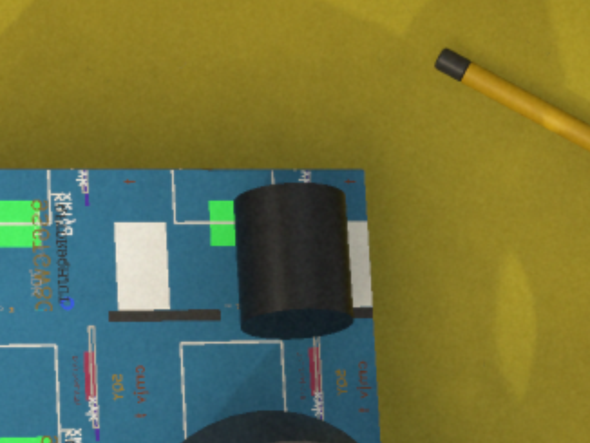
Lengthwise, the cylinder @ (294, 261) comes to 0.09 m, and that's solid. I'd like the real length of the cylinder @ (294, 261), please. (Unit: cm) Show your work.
True span = 9.0 cm (your figure)
There's nothing to calculate: the length is 9.0 cm.
